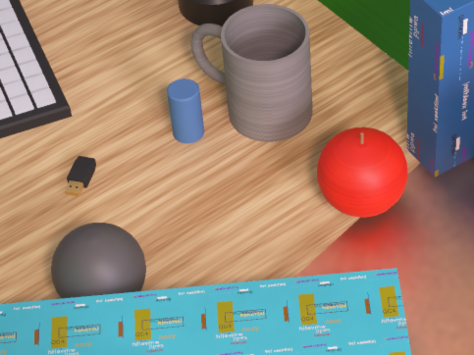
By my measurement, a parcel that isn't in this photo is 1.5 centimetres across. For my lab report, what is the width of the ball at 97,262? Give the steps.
Depth ~ 111.7 cm
Edges: (52, 262), (144, 254)
Span in the image = sqrt((144 - 52)**2 + (262 - 254)**2) = 92 px
Focal length ~ 1510 px
True span = depth * span in the image / focal length = 111.7 * 92 / 1510 = 6.8 cm
